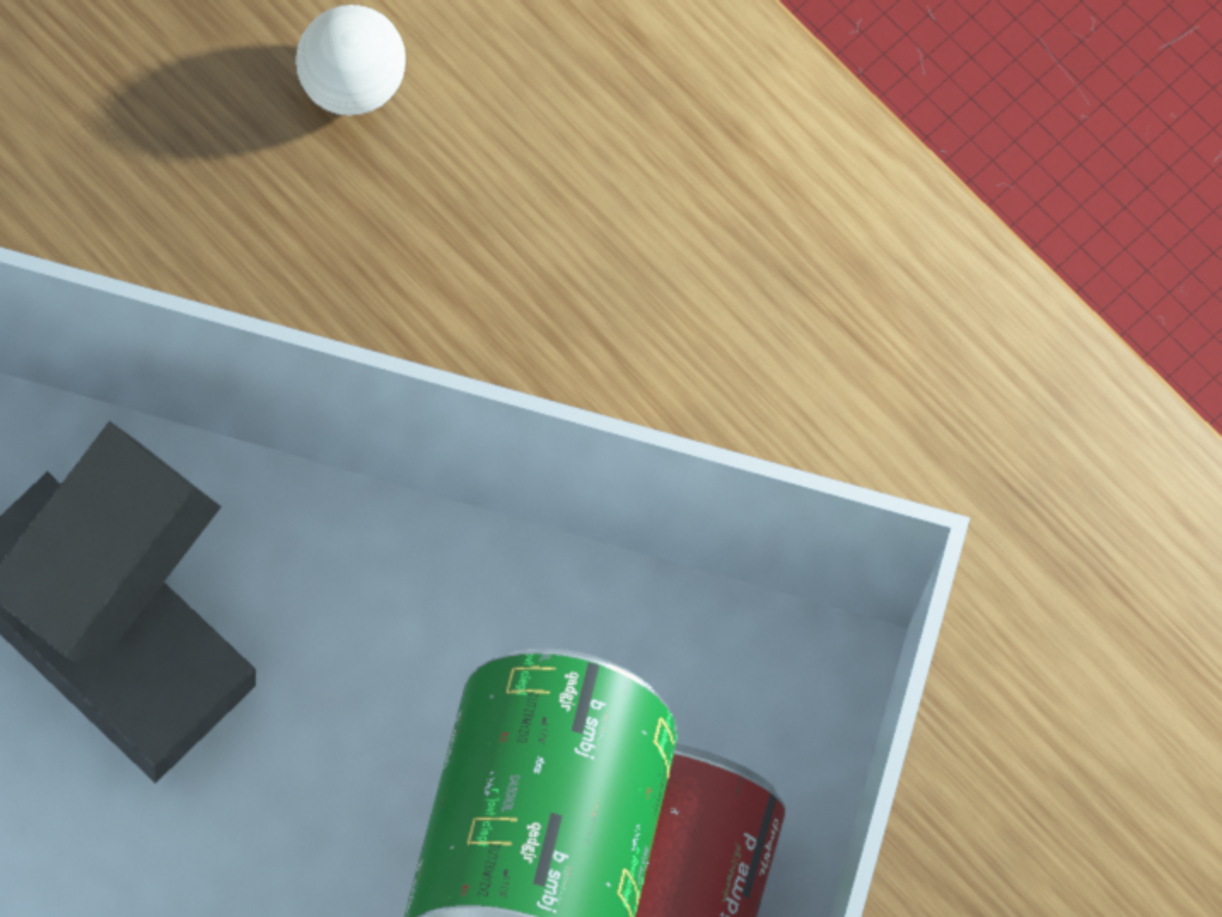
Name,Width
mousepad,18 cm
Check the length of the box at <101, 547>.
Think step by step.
Depth ≈ 183.2 cm
Opposite edges: (35, 632), (166, 463)
Size in pixels = √((166 - 35)² + (632 - 463)²) = 214 px
Focal length ≈ 5270 px
Actual size = depth · size in pixels / focal length = 183.2 · 214 / 5270 = 7.4 cm
